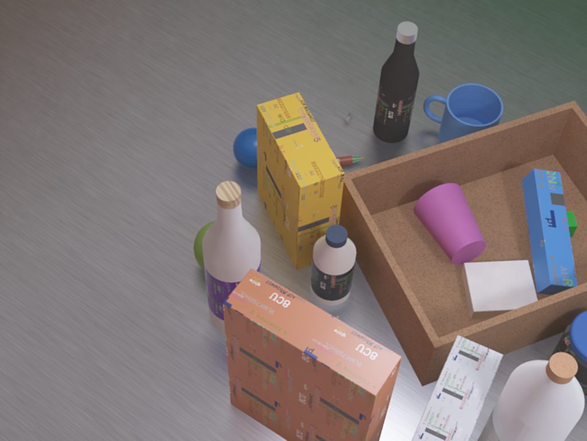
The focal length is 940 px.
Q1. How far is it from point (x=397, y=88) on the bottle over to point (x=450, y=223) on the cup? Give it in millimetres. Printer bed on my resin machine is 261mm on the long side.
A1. approximately 230mm

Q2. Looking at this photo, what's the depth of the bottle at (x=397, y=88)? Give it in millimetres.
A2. approximately 1450mm

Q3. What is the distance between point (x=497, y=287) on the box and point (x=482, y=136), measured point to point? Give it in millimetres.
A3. approximately 229mm

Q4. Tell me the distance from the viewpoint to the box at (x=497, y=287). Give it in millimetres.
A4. approximately 1376mm

